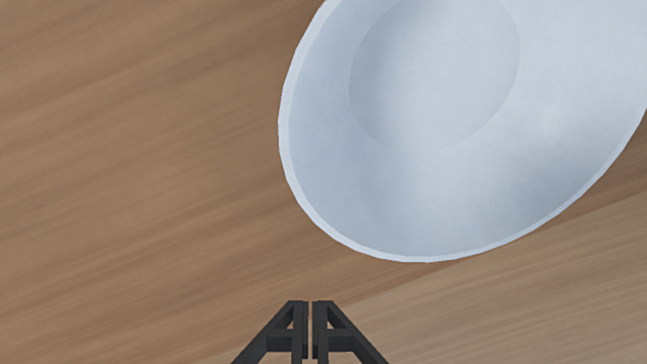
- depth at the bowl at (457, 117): 19.2 centimetres
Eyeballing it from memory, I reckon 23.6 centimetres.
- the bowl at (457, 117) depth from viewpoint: 19.2 centimetres
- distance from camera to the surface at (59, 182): 18.3 centimetres
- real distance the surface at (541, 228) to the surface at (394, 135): 10.7 centimetres
